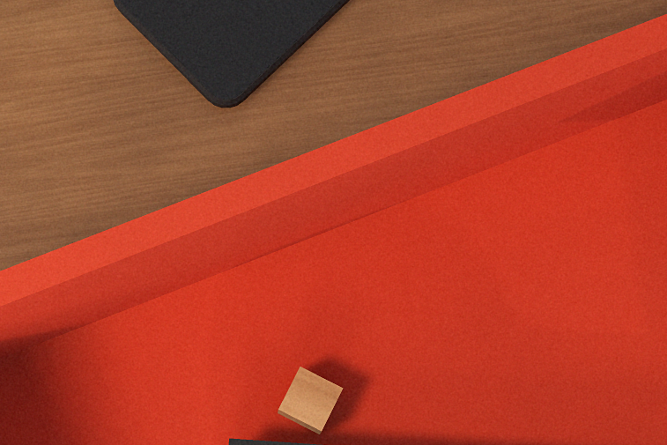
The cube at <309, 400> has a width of 18 mm.
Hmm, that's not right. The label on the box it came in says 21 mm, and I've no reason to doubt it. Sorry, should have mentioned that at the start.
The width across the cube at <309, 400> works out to 21 mm.
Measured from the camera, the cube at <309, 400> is 954 mm away.
